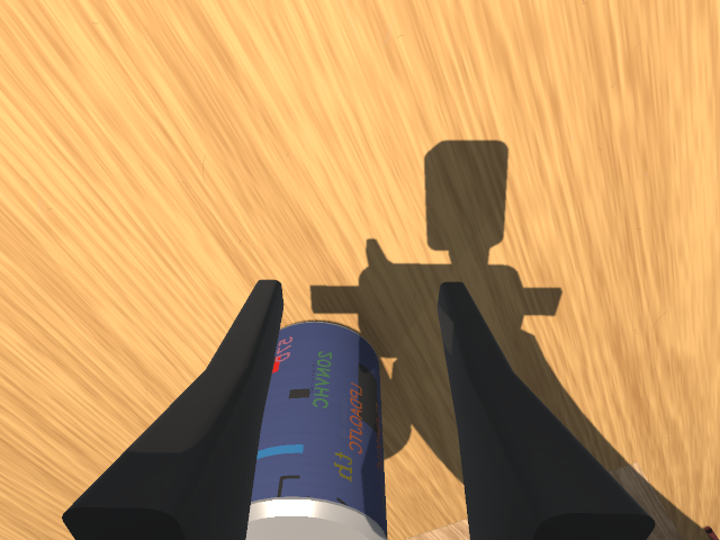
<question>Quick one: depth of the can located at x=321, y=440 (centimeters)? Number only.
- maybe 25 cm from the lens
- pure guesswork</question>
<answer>19.4</answer>
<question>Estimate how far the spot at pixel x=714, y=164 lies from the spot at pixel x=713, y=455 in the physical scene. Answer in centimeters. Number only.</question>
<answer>23.7</answer>
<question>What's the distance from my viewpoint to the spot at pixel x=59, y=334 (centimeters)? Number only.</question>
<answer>26.7</answer>
